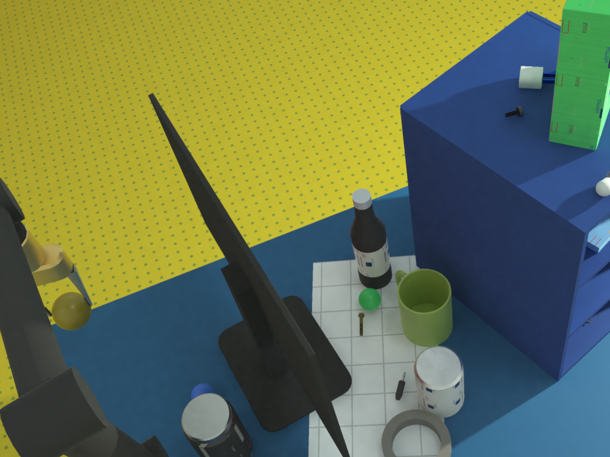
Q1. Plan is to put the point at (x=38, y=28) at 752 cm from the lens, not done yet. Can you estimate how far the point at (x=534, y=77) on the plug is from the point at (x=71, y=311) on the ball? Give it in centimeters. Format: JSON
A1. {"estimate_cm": 83}

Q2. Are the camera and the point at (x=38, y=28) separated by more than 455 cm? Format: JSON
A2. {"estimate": false}

